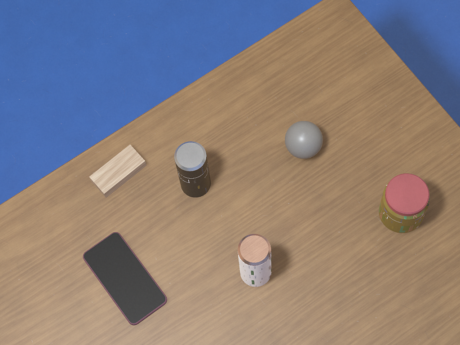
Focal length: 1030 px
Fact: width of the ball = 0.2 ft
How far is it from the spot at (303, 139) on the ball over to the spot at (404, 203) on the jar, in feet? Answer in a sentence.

The spot at (303, 139) on the ball and the spot at (404, 203) on the jar are 0.6 ft apart.

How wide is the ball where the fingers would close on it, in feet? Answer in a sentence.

The width of the ball is 0.2 ft.

